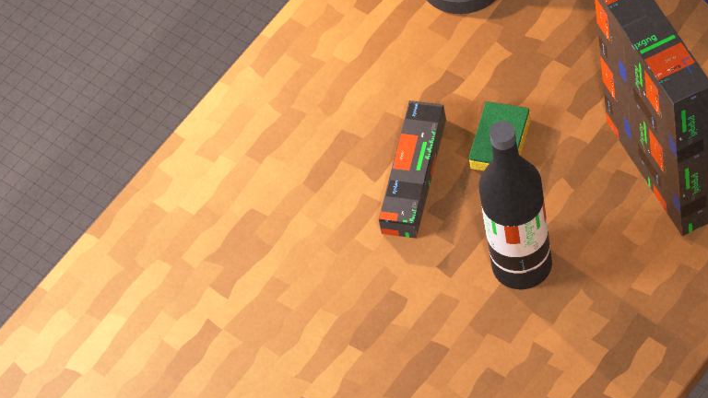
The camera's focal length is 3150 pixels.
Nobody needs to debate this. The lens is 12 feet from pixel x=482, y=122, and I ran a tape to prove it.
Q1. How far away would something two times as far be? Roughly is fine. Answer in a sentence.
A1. Going by the figure you gave, it's 24 feet.

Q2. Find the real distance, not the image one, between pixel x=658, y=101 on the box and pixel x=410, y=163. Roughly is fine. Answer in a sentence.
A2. It comes to 1 foot.

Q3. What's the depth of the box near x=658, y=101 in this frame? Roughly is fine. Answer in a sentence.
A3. That's 11 feet.

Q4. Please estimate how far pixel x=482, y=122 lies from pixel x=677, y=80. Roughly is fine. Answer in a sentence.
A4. I get 1 foot.

